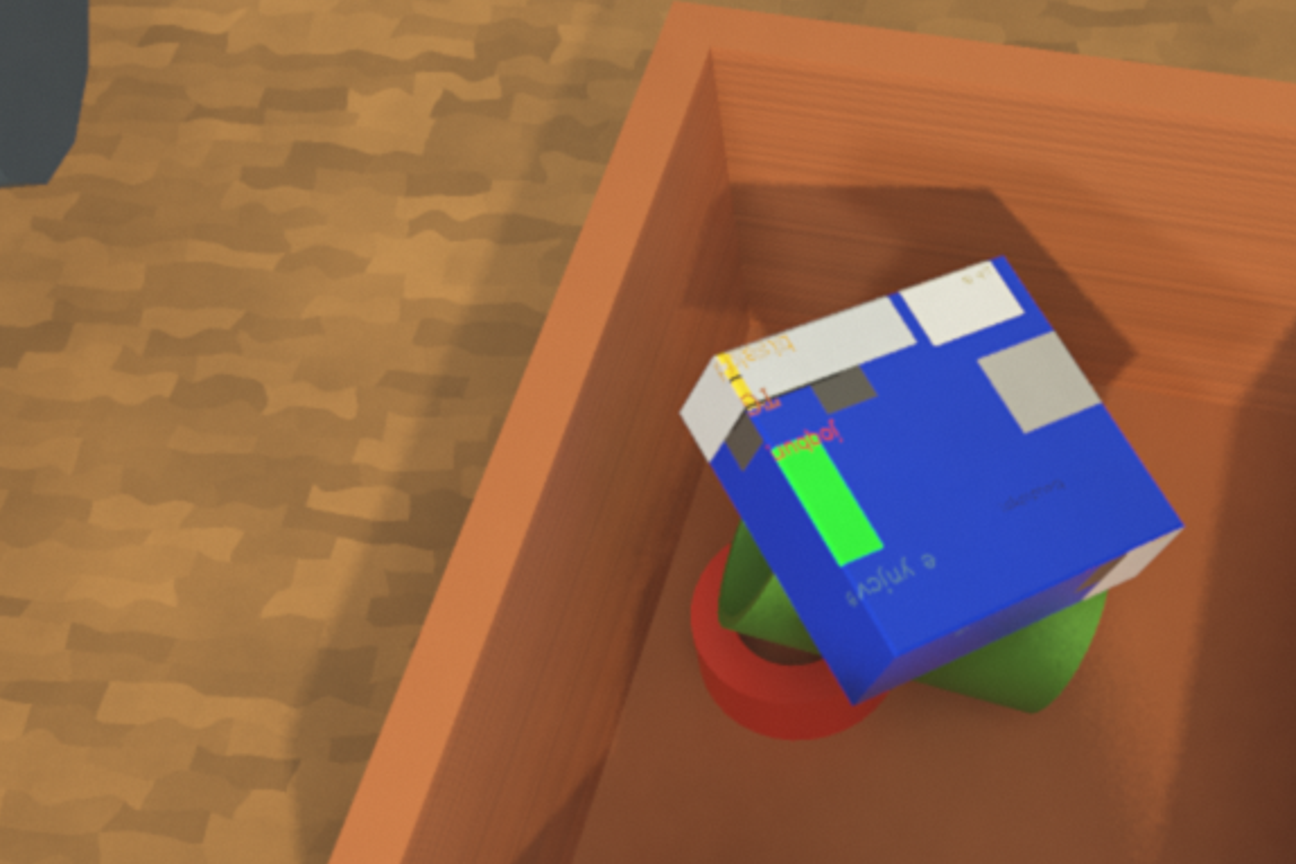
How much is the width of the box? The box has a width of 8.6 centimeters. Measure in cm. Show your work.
Real size ≈ 8.6 cm (your figure)
There's nothing to calculate: the width is 8.6 cm.
